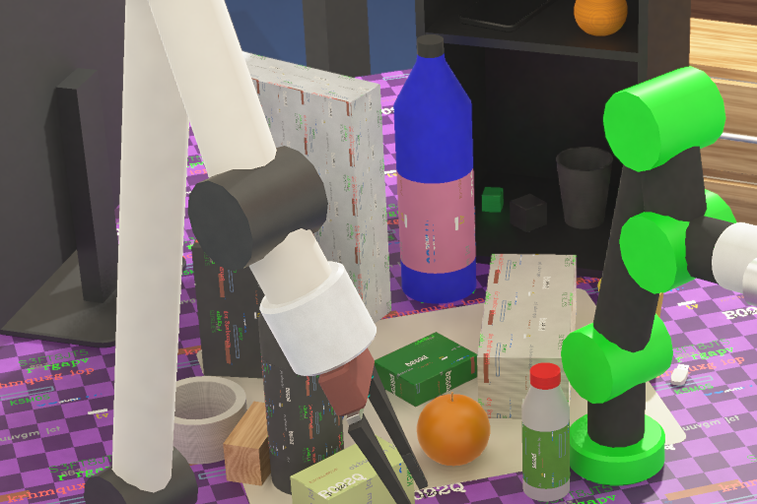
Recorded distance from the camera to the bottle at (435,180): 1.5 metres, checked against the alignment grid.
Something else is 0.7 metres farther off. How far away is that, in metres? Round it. 2.2 metres
